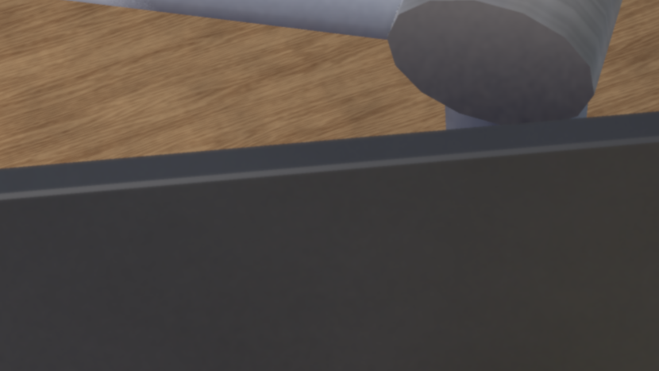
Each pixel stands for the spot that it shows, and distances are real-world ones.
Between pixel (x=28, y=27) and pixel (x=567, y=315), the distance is 1550 mm.
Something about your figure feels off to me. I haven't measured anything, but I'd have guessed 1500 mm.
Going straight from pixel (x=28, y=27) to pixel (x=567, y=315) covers 1550 mm.
